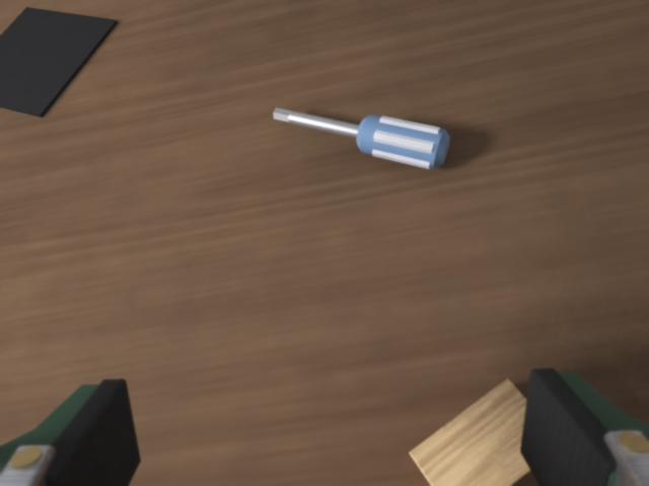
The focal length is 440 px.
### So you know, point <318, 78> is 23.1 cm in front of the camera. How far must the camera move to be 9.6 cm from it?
That comes to 13.5 cm.

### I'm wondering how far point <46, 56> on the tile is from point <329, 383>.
I get 26.9 cm.

